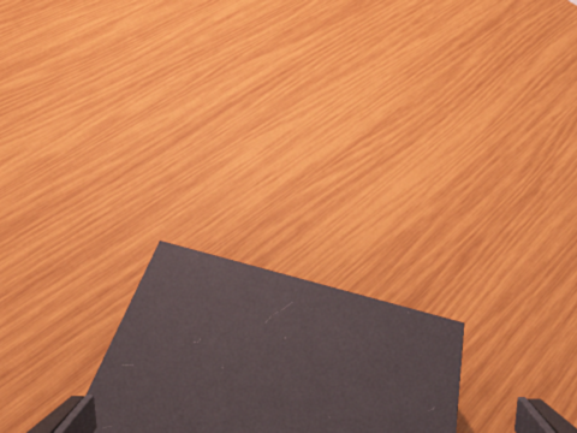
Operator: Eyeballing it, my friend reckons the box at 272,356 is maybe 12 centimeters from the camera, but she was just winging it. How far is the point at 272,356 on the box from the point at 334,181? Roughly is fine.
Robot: 19 centimeters
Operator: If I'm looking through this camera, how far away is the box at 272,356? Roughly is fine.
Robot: 22 centimeters
